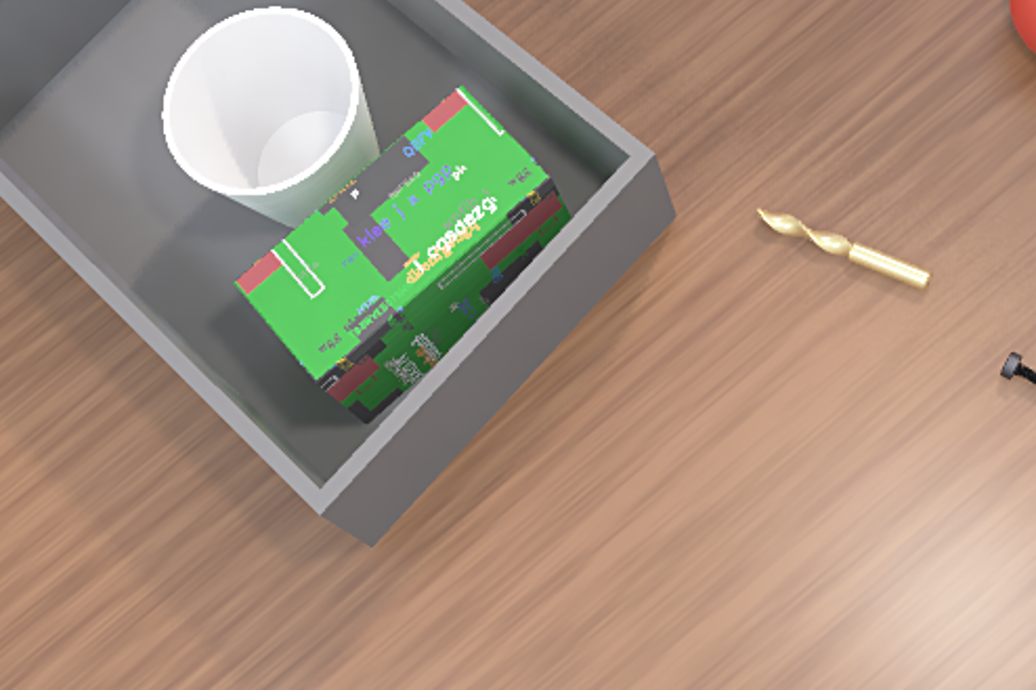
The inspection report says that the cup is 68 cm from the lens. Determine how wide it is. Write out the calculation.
Distance from the camera = 68.0 cm (from the question)
Edges: (196, 177), (346, 46)
Size in pixels = sqrt((346 - 196)^2 + (177 - 46)^2) = 199 px
Focal length: about 1750 px
Real size = distance from the camera * size in pixels / focal length = 68.0 * 199 / 1750 = 7.7 cm
